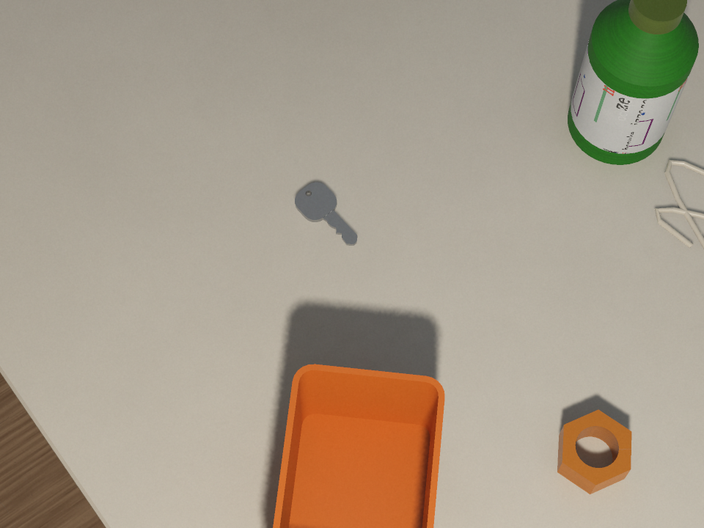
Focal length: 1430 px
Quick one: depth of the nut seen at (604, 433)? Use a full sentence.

The camera depth at the nut seen at (604, 433) is 81.9 centimeters.

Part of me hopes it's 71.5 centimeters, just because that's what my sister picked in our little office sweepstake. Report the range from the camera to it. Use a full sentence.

The depth of the nut seen at (604, 433) is 81.9 centimeters.

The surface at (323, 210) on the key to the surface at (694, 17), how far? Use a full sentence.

A string stretched from the surface at (323, 210) on the key to the surface at (694, 17) would measure 28.3 centimeters.

